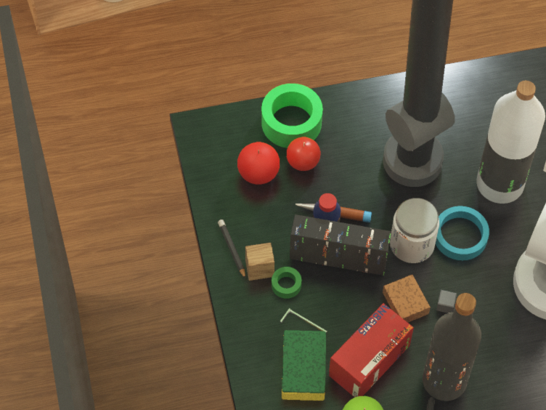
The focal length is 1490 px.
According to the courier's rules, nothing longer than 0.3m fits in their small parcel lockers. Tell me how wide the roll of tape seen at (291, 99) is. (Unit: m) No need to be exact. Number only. 0.1
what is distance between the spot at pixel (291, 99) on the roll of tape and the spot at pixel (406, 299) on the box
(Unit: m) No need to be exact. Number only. 0.5
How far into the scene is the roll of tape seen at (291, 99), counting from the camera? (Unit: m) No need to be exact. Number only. 2.8
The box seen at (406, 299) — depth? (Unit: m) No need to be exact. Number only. 2.6
